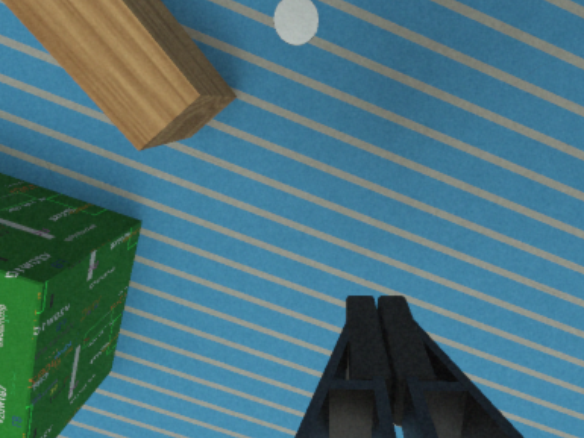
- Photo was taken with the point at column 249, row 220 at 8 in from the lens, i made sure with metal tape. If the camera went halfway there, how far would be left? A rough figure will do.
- 4 in
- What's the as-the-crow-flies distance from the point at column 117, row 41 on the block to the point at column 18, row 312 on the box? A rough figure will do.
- 4 in
